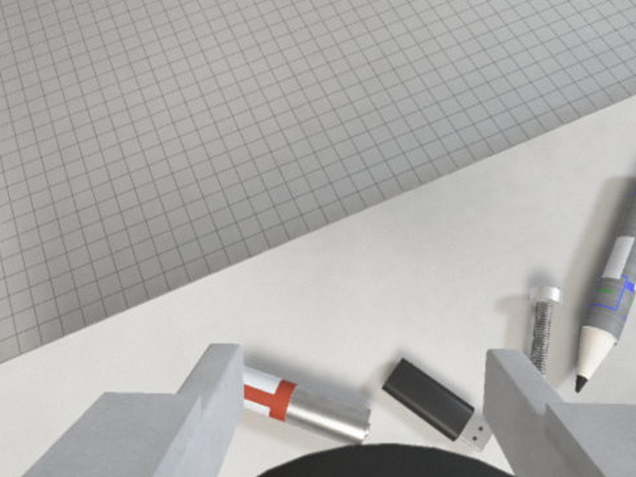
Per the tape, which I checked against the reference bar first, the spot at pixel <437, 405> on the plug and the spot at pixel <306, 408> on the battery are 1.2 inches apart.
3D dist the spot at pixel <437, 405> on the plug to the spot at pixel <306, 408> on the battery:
1.2 inches
